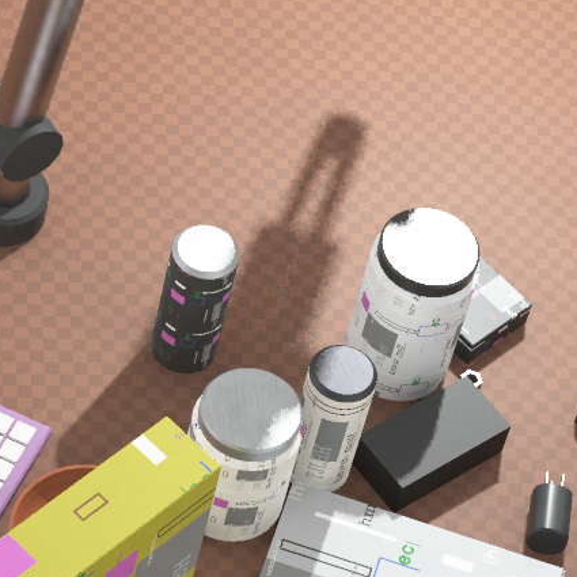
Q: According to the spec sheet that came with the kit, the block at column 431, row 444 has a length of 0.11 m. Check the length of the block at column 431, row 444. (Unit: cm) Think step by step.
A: Real size ≈ 11.0 cm, as given
Answer: 11.0 cm
